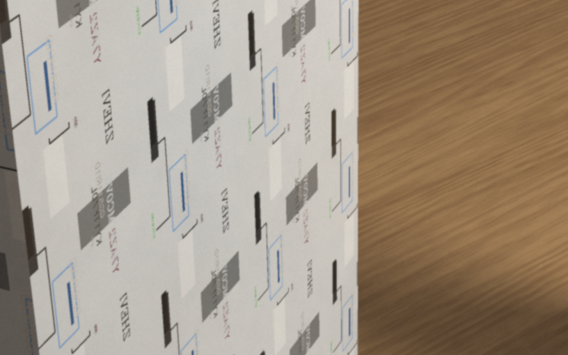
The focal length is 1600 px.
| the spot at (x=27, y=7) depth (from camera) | 14.7 inches |
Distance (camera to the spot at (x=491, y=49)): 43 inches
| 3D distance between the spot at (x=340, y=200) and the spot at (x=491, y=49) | 18.8 inches |
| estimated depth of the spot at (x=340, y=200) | 25.2 inches |
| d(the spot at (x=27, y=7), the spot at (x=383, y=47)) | 28.1 inches |
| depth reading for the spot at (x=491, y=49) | 43 inches |
